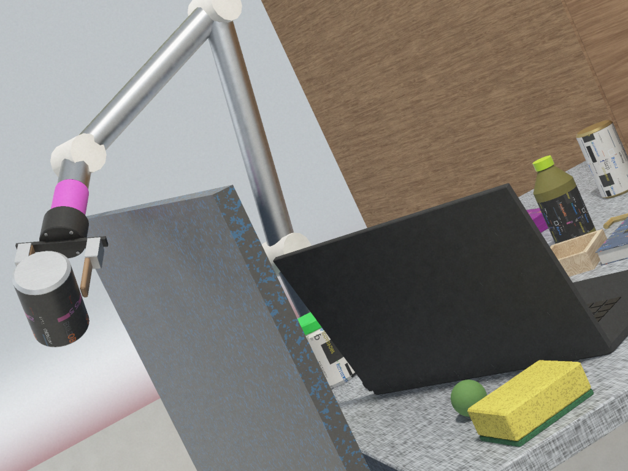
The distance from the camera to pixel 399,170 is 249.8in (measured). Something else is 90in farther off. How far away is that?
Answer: 339.8in.
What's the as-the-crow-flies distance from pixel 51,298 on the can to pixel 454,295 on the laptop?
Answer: Around 19.7in.
